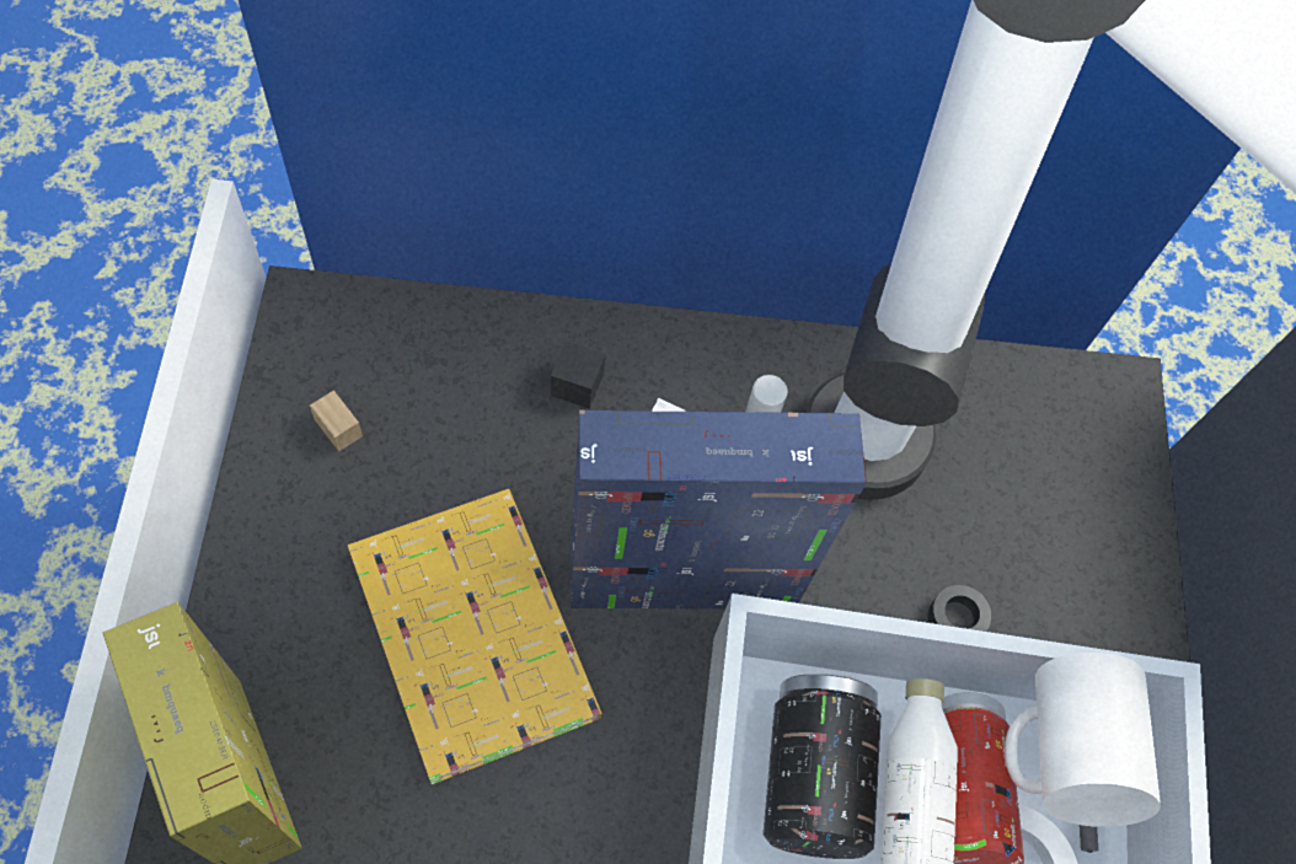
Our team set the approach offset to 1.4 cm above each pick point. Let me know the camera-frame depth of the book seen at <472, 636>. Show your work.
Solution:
Real span ≈ 15.4 cm
Opposite edges: (390, 664), (556, 605)
Apparent span = sqrt((556 - 390)^2 + (664 - 605)^2) = 176 px
Focal length ≈ 1280 px
Distance = focal length * real span / apparent span = 1280 * 15.4 / 176 = 112.0 cm
